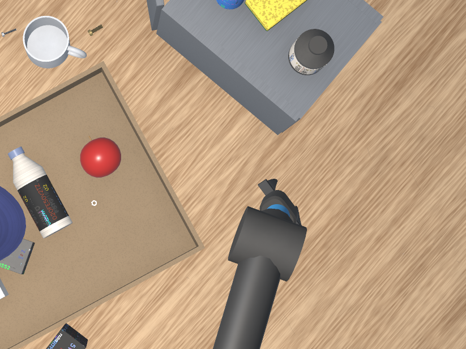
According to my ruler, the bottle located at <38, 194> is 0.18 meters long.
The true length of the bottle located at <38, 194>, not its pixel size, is 0.18 meters.
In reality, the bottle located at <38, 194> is 0.06 meters wide.
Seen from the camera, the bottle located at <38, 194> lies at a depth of 2.96 meters.
